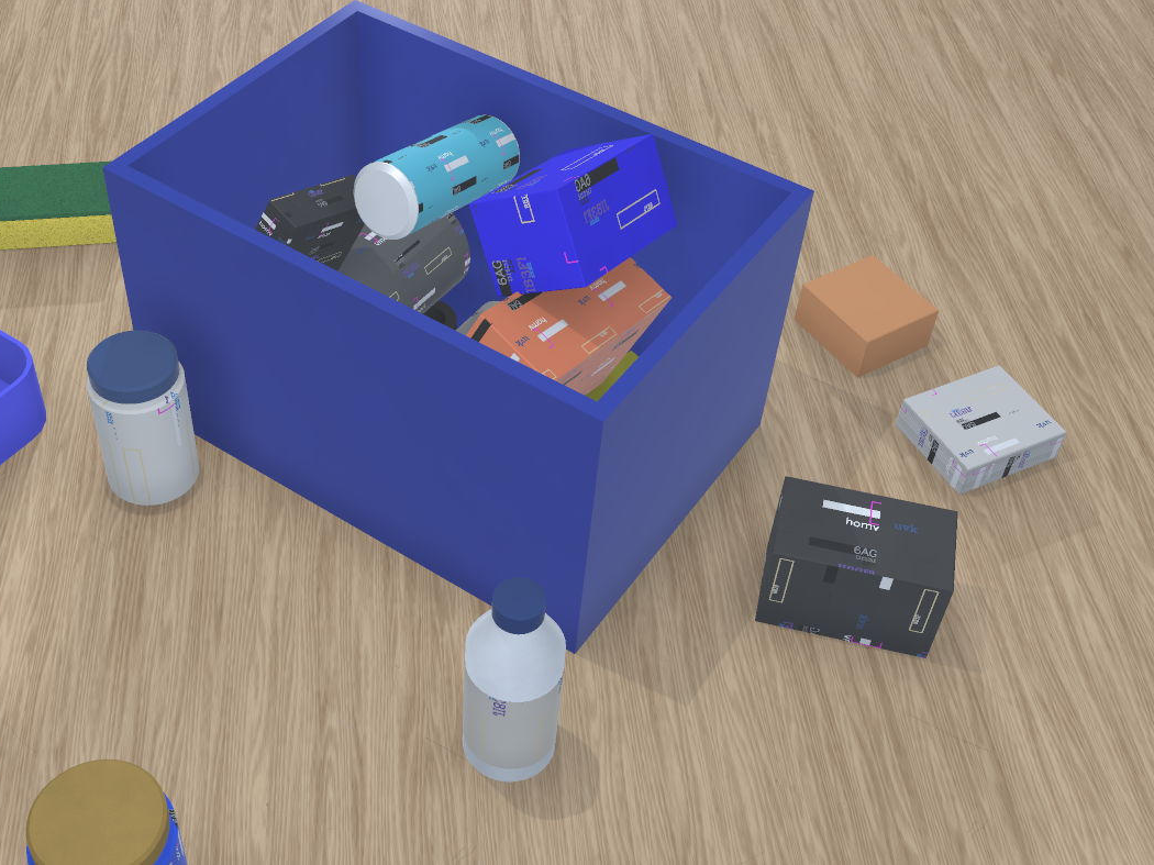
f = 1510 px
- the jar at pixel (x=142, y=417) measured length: 124 mm
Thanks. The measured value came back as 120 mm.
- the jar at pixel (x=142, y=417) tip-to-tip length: 120 mm
